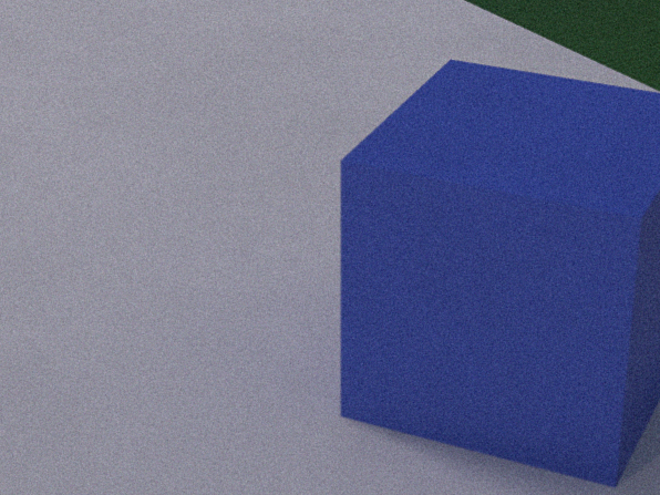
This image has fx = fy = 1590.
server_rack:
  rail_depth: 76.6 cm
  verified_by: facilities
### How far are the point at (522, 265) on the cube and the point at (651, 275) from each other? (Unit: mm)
approximately 20 mm

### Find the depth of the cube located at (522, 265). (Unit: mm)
approximately 229 mm

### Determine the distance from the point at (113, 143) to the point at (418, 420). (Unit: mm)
approximately 129 mm

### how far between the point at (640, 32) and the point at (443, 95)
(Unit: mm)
approximately 2362 mm

